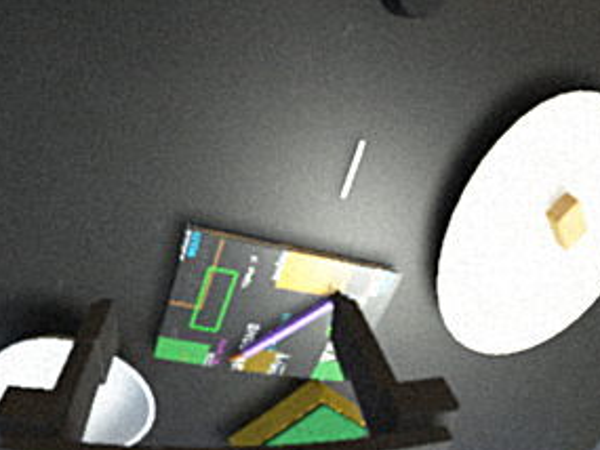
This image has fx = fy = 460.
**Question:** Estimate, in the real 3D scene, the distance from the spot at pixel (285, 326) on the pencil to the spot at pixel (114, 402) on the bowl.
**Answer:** 6.8 inches

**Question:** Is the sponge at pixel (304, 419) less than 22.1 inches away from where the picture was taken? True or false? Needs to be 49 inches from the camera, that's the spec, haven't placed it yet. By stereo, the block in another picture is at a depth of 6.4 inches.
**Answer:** True

